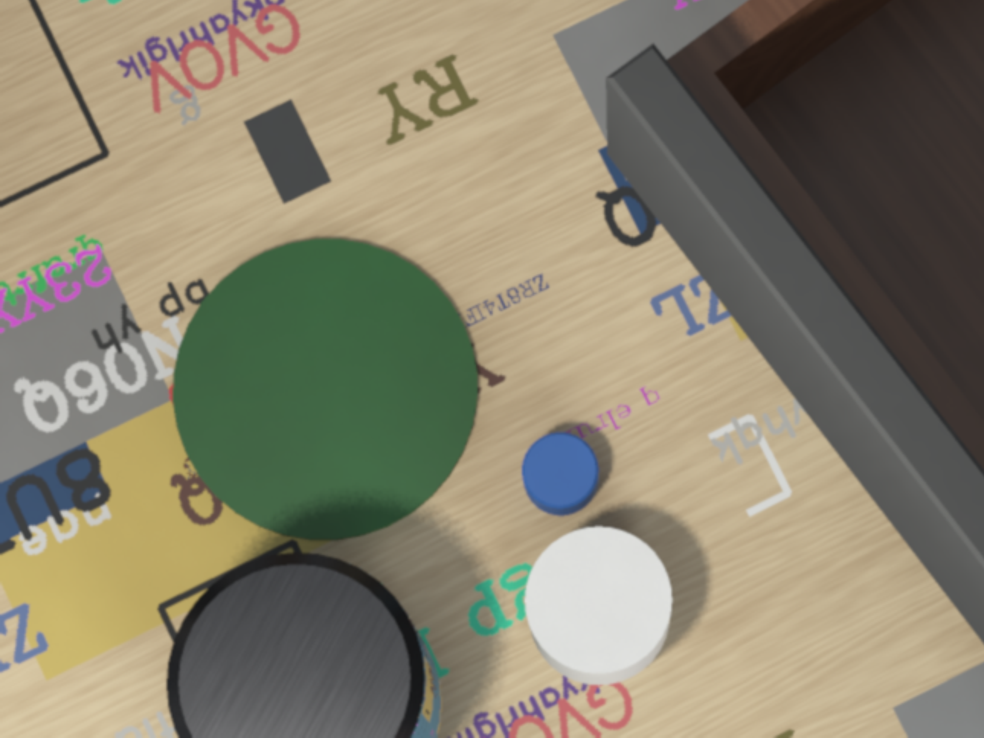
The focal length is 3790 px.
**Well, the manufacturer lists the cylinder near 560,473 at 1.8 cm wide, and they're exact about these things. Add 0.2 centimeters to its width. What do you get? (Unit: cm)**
2 centimeters

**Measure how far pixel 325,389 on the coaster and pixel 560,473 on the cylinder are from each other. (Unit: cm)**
6.3 centimeters

